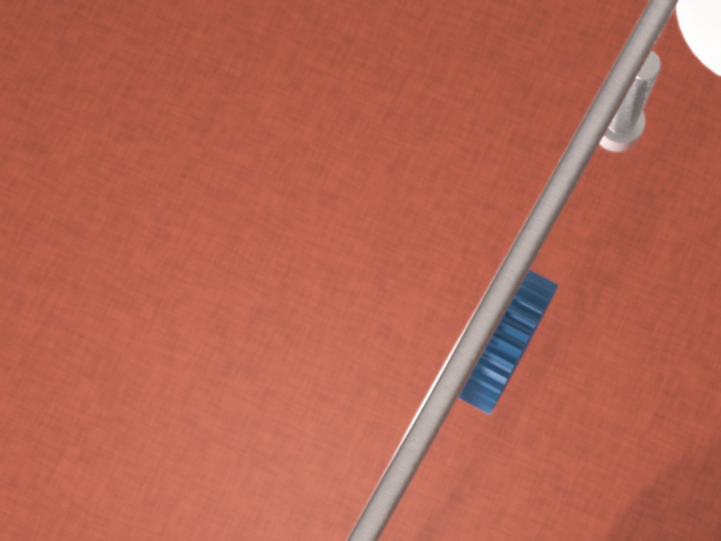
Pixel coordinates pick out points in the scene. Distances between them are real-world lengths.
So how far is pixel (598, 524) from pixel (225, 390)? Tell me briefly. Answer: Straight-line distance, pixel (598, 524) to pixel (225, 390): 209 millimeters.
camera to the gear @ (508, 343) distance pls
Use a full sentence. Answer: The gear @ (508, 343) sits 635 millimeters from the camera.
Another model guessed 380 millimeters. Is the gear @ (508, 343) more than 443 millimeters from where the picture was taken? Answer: yep
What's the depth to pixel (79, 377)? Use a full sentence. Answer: Relative to the camera, pixel (79, 377) sits at a depth of 1050 millimeters.
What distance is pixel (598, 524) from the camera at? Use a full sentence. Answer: Measured from the camera, pixel (598, 524) is 1033 millimeters away.
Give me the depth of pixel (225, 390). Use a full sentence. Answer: Measured from the camera, pixel (225, 390) is 1049 millimeters away.
